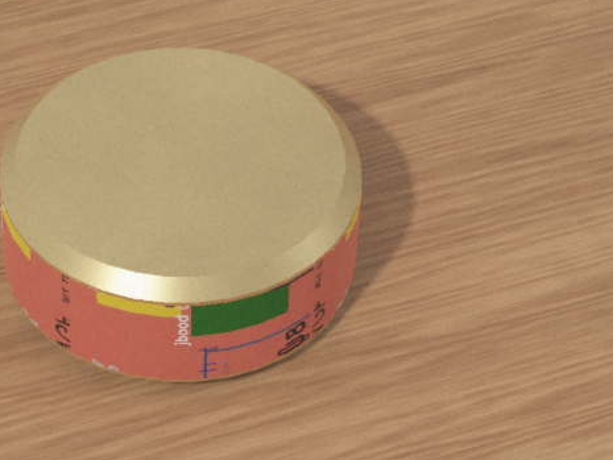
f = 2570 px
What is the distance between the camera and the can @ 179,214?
~586 mm
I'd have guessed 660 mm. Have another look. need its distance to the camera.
~586 mm
